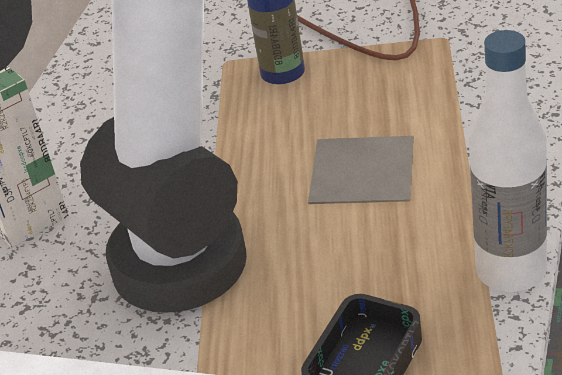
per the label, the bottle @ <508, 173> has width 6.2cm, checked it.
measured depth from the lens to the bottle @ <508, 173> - 103.4cm
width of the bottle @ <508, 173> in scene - 6.2cm
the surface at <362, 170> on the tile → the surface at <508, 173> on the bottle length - 26.2cm
